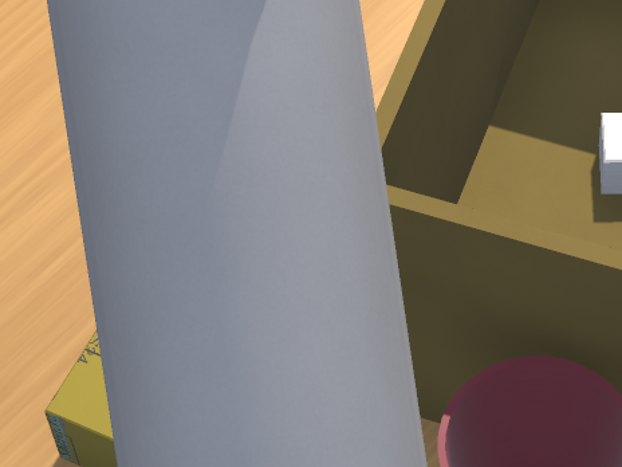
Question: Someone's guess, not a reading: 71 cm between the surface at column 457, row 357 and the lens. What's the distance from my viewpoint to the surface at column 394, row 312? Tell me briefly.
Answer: Along the camera's viewing axis, the surface at column 394, row 312 is 45.2 cm out.

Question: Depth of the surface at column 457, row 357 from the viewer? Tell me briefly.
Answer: The surface at column 457, row 357 has a depth from the camera of 95.6 cm.

